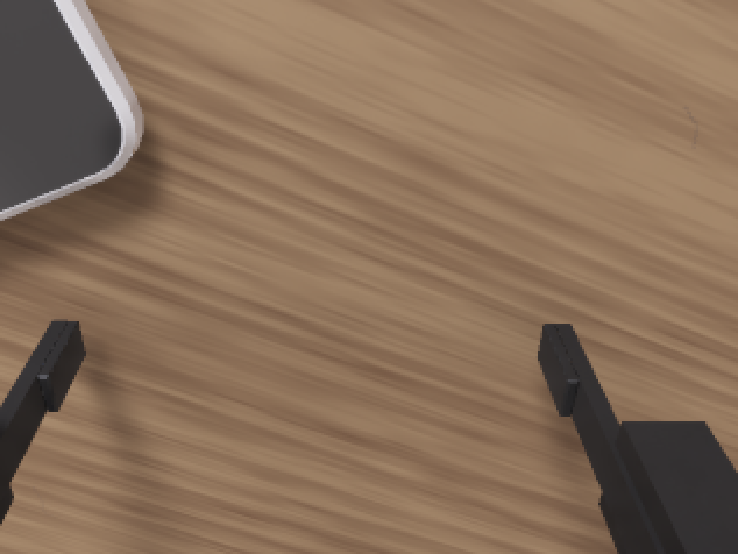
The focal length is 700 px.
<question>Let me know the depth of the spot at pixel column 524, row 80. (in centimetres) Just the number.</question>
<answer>12.4</answer>
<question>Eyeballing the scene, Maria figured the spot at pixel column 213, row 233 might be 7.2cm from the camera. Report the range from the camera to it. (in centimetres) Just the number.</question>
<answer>13.8</answer>
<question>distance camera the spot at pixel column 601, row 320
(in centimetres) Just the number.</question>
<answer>15</answer>
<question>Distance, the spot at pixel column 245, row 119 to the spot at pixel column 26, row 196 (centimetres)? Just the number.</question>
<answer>4.3</answer>
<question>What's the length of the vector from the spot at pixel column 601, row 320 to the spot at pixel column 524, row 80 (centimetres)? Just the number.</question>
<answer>5.5</answer>
